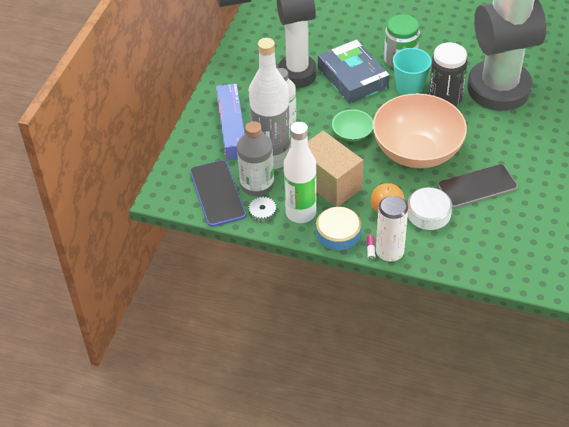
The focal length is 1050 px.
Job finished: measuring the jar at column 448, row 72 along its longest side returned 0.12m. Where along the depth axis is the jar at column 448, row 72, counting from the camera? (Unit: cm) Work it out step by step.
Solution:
Real size = 12.0 cm (given)
Edge pixels: (444, 100), (452, 43)
Size in the image = sqrt((452 - 444)**2 + (100 - 43)**2) = 58 px
Depth = focal length * real size / size in the image = 1050 * 12.0 / 58 = 217.2 cm
